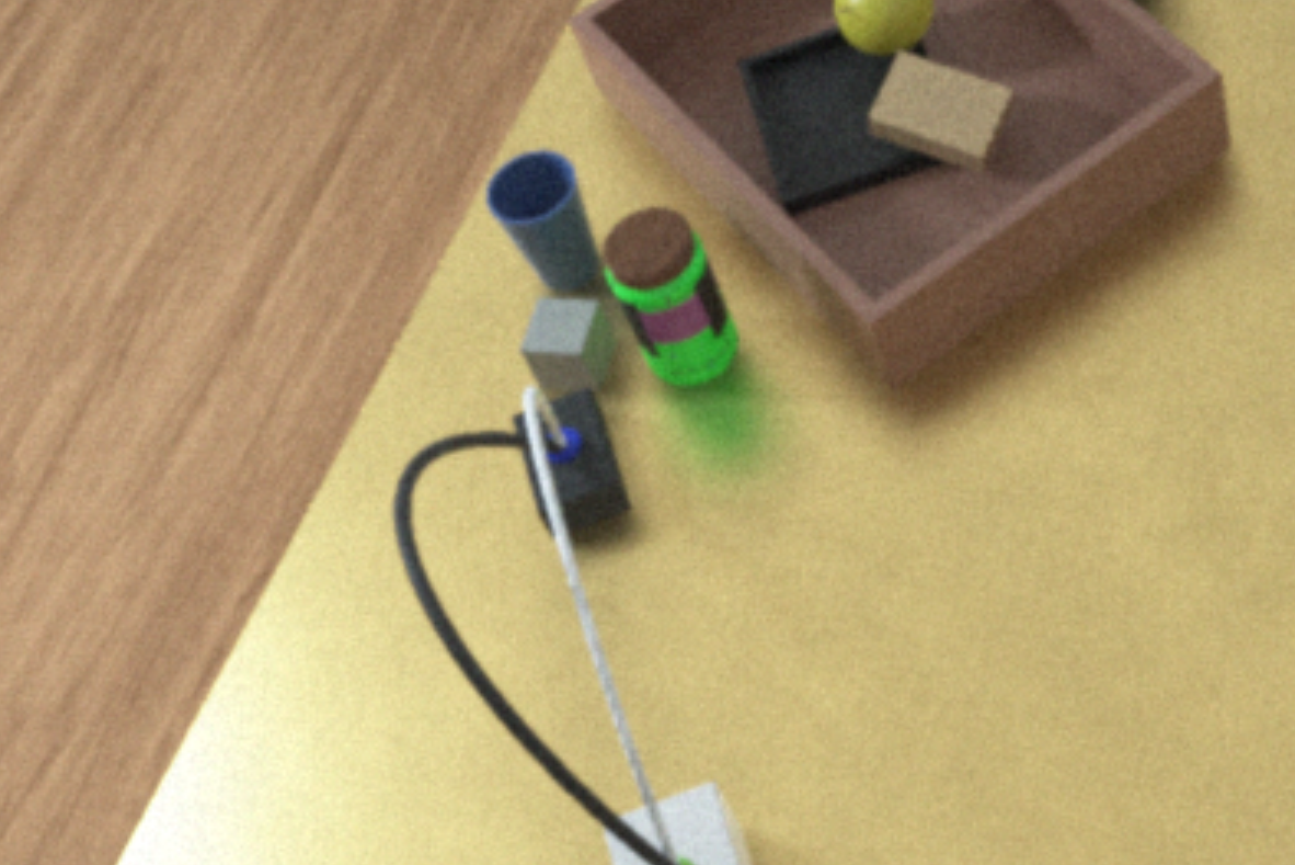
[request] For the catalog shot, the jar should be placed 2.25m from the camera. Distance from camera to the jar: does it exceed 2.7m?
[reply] no
